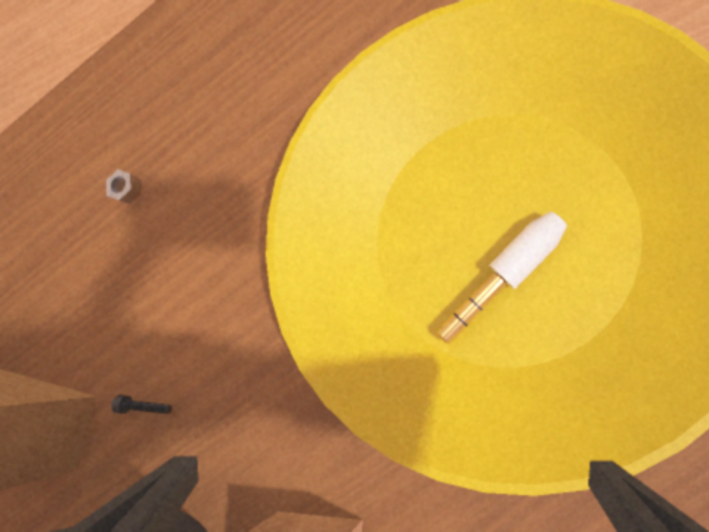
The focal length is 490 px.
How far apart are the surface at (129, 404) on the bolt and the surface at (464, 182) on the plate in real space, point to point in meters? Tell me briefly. About 0.163 metres.
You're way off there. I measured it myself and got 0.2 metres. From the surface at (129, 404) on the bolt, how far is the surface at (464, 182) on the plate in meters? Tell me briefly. 0.2 metres
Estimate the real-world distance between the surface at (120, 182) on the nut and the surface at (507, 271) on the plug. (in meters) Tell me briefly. Straight line: 0.221 metres.
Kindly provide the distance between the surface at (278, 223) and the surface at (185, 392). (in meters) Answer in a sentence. I get 0.103 metres.
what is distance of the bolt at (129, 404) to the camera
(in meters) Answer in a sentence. The depth is 0.26 metres.
